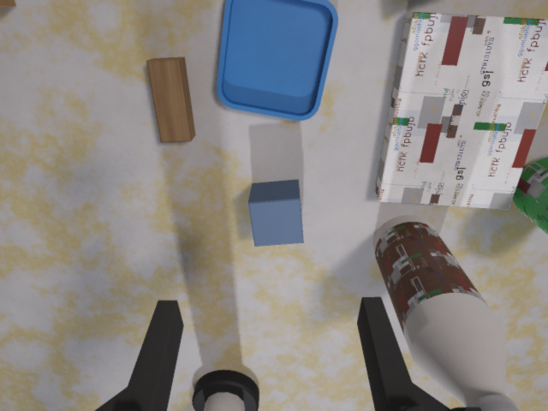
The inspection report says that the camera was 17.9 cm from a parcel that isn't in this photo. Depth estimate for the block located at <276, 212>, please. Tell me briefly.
The block located at <276, 212> sits 36.2 cm from the camera.

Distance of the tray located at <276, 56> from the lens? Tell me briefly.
The camera sees the tray located at <276, 56> at a depth of 34.5 cm.

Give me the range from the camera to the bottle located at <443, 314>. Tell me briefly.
The bottle located at <443, 314> sits 28.1 cm from the camera.

